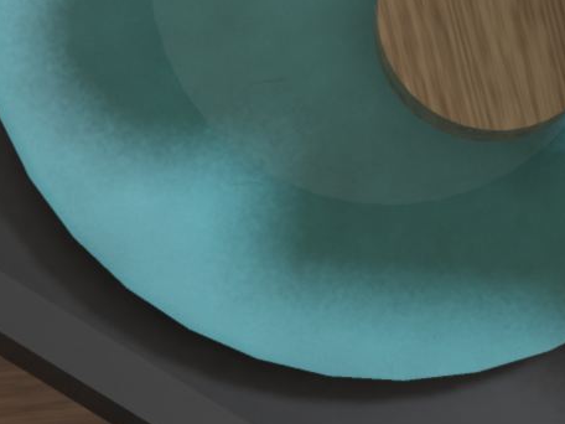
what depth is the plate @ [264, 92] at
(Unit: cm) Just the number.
102.6

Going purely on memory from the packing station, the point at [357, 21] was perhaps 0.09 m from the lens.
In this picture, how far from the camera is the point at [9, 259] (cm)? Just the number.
102.4

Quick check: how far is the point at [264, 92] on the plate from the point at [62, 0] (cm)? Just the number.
6

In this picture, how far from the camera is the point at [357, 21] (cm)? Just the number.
102.8

